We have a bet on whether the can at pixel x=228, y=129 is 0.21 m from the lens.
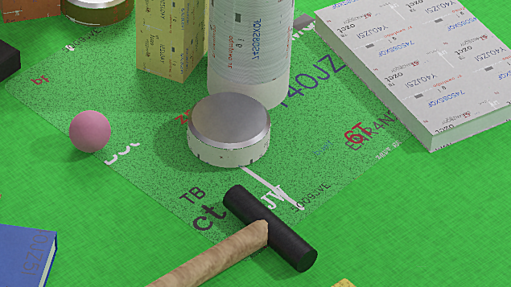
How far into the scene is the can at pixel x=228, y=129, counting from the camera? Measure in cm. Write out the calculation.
Real span: about 8.3 cm
Edge pixels: (187, 130), (269, 130)
Apparent span = 269 - 187 = 82 px
Focal length: about 1660 px
Distance from the camera = focal length * real span / apparent span = 1660 * 8.3 / 82 = 168.0 cm
